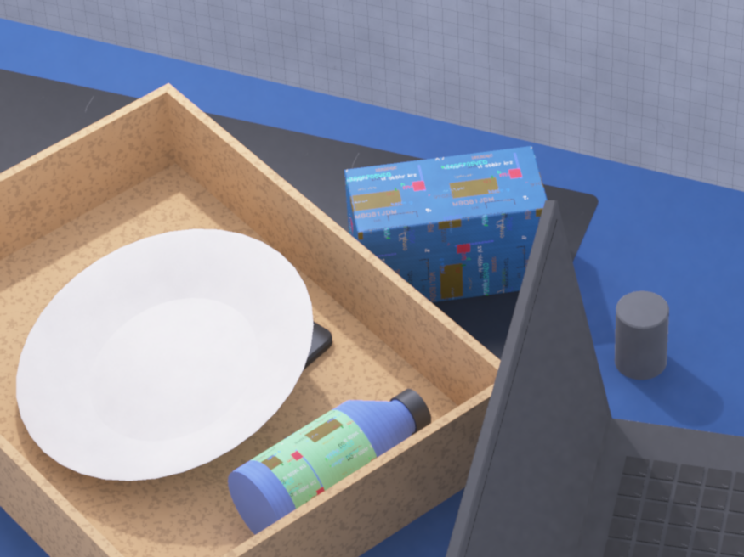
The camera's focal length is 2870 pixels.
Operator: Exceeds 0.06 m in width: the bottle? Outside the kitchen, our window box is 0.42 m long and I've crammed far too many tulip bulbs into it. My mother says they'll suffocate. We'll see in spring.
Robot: no
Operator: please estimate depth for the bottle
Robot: About 1.91 m.
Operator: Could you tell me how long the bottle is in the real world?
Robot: It comes to about 0.15 m.
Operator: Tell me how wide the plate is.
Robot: I'd estimate 0.22 m.
